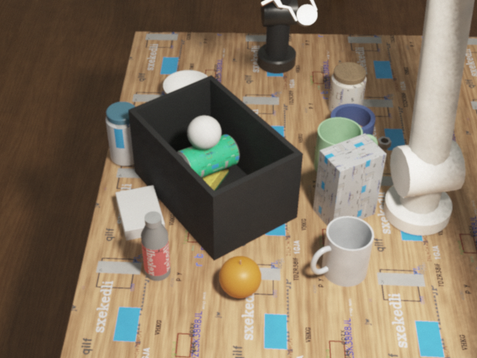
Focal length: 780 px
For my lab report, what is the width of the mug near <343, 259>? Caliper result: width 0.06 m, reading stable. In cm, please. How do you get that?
Real size = 6.0 cm, as given
No estimate is needed, so the answer is 6.0 cm.
